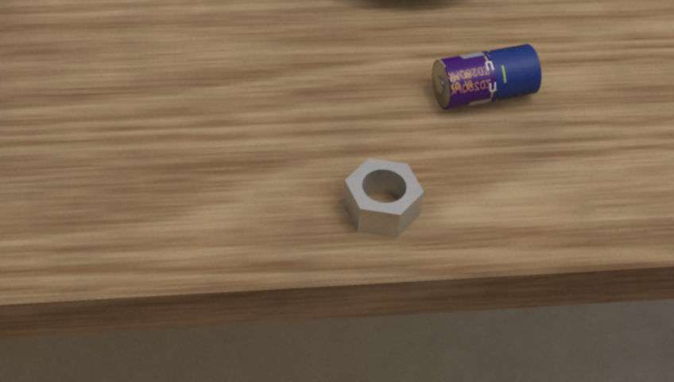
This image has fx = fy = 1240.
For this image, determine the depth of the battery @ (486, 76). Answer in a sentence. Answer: The camera sees the battery @ (486, 76) at a depth of 621 millimetres.
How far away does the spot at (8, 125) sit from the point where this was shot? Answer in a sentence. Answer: The distance between the lens and the spot at (8, 125) is 609 millimetres.
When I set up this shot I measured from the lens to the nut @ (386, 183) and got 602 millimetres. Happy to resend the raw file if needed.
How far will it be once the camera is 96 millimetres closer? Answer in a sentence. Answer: That would be 506 millimetres.
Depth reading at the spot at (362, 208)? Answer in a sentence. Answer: Relative to the camera, the spot at (362, 208) sits at a depth of 578 millimetres.
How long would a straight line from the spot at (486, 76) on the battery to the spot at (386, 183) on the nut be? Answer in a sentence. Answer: Measured point to point, the spot at (486, 76) on the battery and the spot at (386, 183) on the nut are 82 millimetres apart.
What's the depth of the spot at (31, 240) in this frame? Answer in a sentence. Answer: The distance from the camera to the spot at (31, 240) is 575 millimetres.
